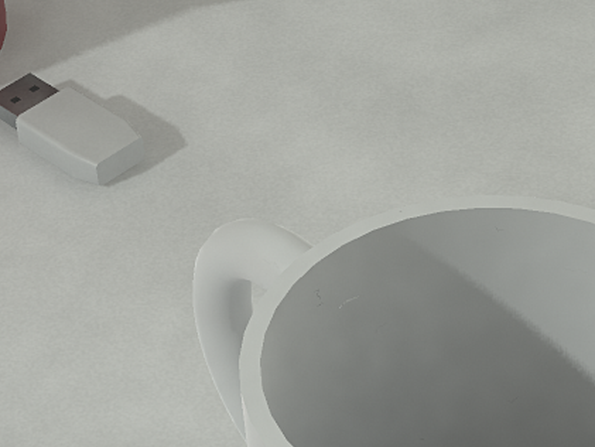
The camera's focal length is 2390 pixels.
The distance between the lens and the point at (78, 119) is 50.4 centimetres.
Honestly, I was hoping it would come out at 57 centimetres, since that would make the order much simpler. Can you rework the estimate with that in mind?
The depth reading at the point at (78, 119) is 50.4 centimetres.
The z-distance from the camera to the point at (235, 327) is 39.7 centimetres.
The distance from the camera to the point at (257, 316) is 34.5 centimetres.
